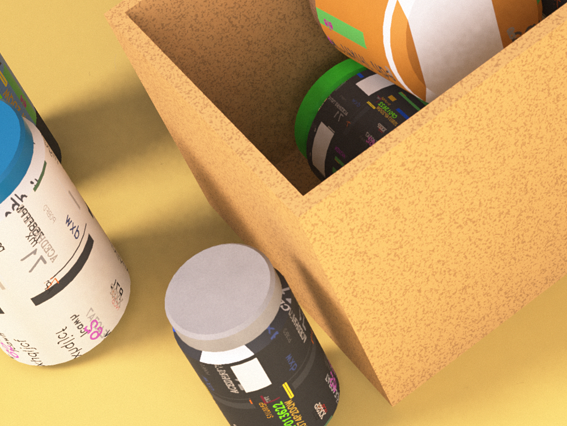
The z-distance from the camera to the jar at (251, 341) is 86.4 cm.
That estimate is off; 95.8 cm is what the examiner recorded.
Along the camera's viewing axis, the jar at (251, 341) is 95.8 cm out.
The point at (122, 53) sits 130 cm from the camera.
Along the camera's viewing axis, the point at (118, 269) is 113.2 cm out.
